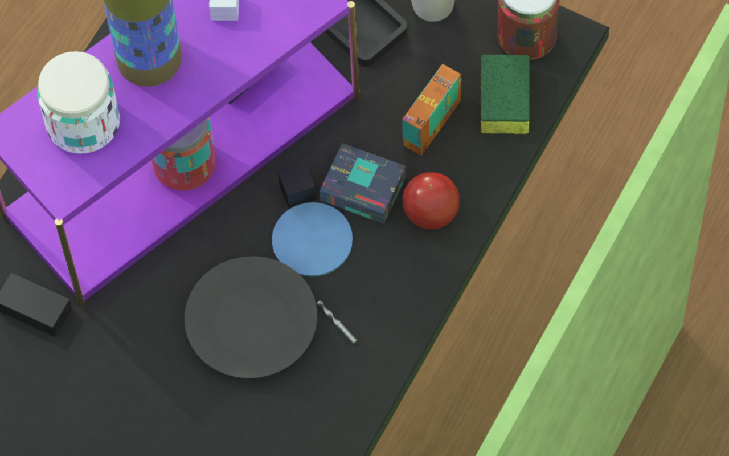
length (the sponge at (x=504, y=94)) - 0.1 m
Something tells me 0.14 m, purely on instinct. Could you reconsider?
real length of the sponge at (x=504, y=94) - 0.1 m
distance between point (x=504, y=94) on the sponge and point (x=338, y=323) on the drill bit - 0.35 m
